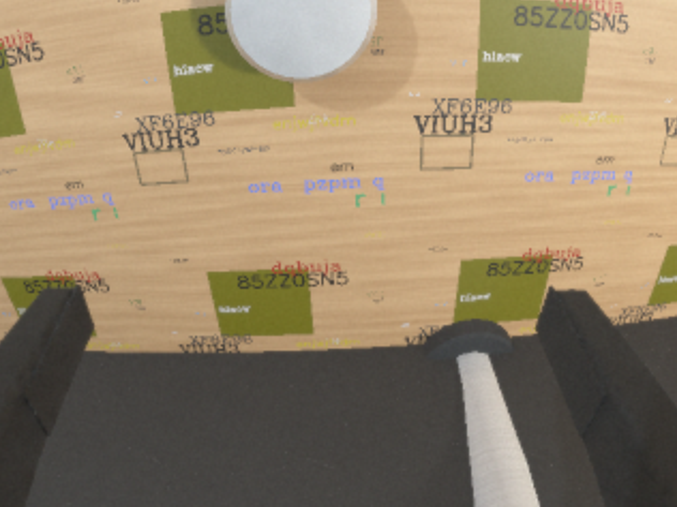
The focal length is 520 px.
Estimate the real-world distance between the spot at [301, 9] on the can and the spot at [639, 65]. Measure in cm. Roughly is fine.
24 cm
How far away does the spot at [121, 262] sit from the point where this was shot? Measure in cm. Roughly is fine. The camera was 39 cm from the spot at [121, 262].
39 cm
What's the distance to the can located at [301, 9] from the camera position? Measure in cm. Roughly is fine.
26 cm
